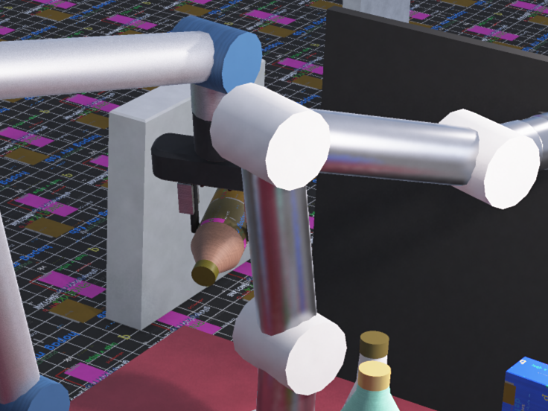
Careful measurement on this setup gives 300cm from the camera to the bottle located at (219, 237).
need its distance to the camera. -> 300cm
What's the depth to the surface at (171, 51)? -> 274cm
